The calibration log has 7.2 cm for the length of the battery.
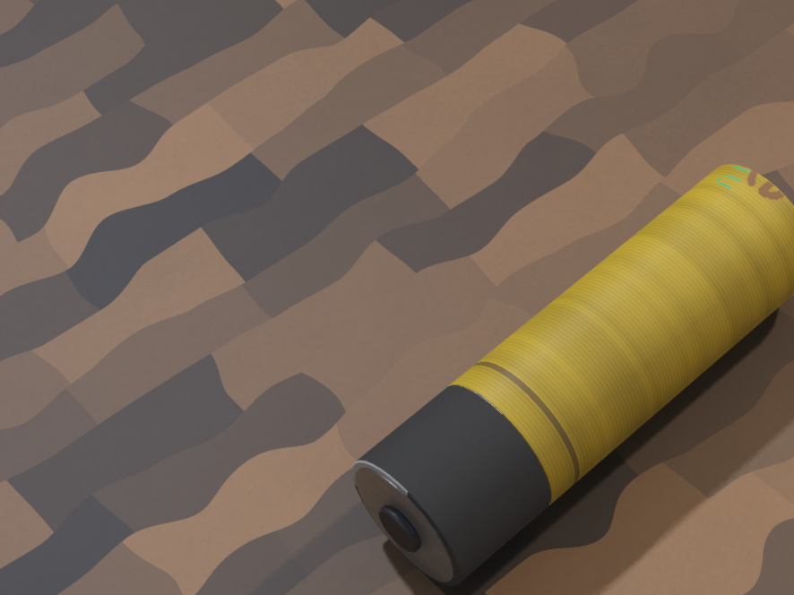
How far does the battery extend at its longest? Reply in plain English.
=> No need to estimate: it's 7.2 cm.
